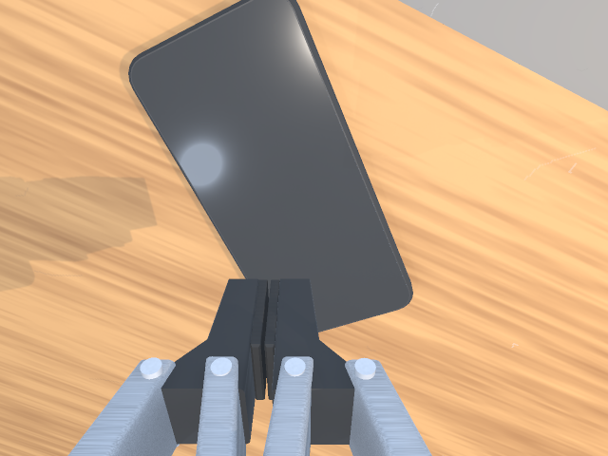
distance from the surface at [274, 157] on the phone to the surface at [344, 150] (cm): 2.9
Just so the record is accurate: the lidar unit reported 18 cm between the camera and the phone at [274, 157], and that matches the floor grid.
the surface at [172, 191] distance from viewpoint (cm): 20
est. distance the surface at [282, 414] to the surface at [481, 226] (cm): 14.3
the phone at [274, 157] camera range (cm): 18
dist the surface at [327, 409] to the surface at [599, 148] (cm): 15.3
